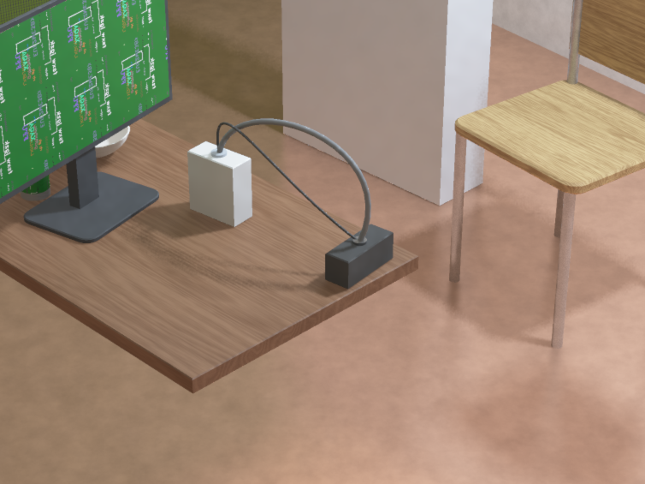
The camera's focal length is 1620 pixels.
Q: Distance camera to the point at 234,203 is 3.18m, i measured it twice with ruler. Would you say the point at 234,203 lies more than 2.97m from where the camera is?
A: Yes.
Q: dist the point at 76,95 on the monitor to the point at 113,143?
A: 0.31m.
